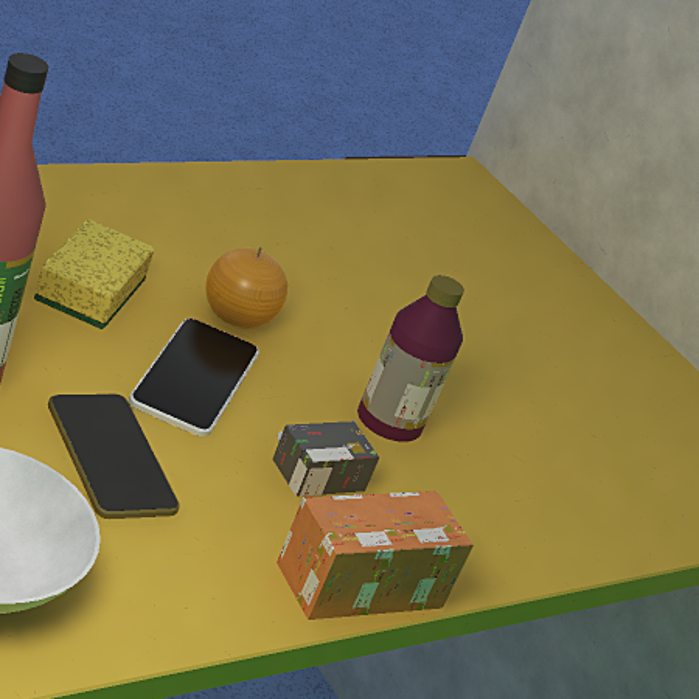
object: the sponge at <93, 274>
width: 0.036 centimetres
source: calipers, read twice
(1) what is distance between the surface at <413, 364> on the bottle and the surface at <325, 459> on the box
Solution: 13 centimetres
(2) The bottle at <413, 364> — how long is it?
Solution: 16 centimetres
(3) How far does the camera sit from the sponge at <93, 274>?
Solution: 151 centimetres
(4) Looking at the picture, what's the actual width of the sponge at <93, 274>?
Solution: 0.036 centimetres can't be right. It looks like about 8 centimetres.
